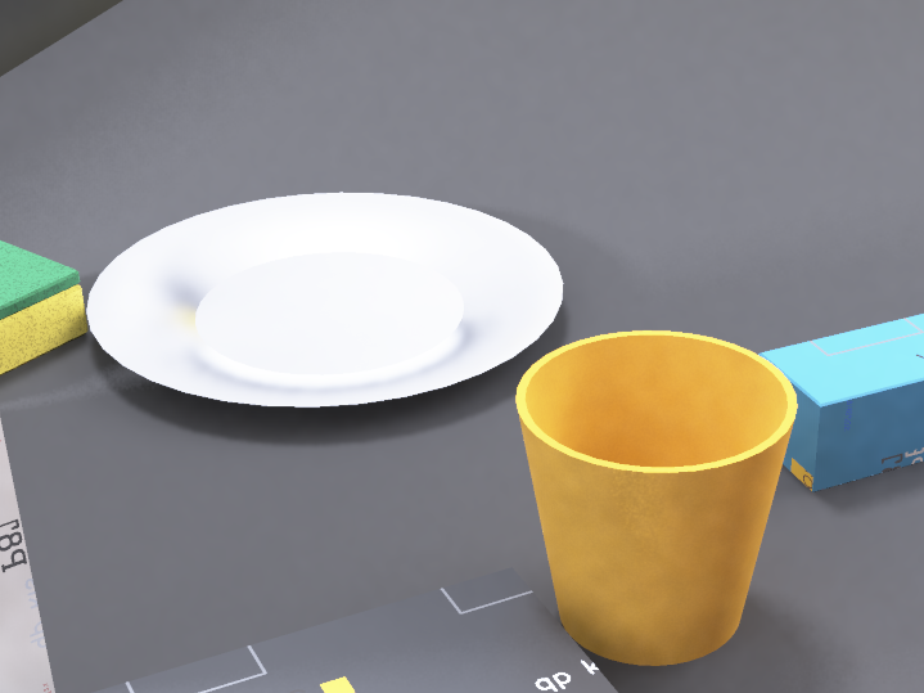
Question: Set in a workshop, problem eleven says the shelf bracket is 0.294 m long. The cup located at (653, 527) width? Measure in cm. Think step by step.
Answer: Distance from the camera ~ 57.2 cm
Opposite edges: (539, 519), (779, 471)
Span in the image = sqrt((779 - 539)**2 + (519 - 471)**2) = 245 px
Focal length ~ 1800 px
Actual span = distance from the camera * span in the image / focal length = 57.2 * 245 / 1800 = 7.8 cm
